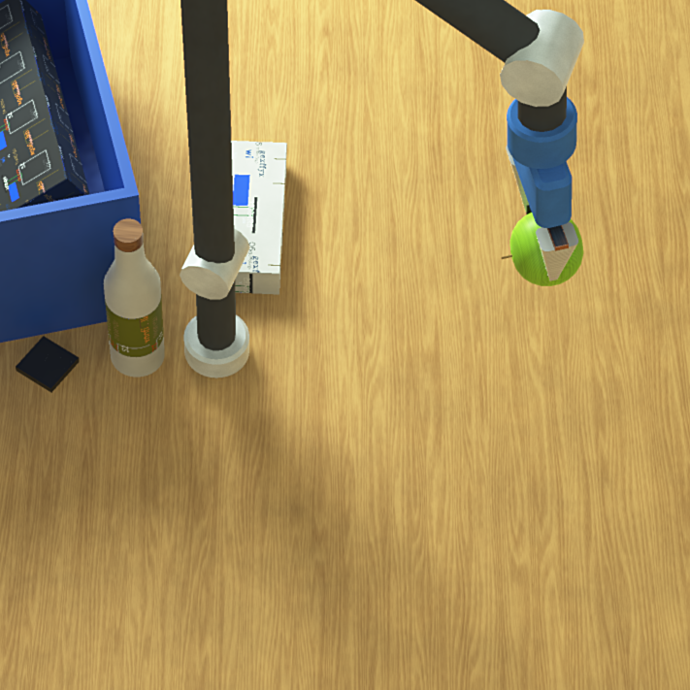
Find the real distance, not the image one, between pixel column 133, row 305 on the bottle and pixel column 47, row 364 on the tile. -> 0.17 m.
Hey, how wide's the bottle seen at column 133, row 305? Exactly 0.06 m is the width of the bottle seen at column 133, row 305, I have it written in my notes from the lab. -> 0.06 m.
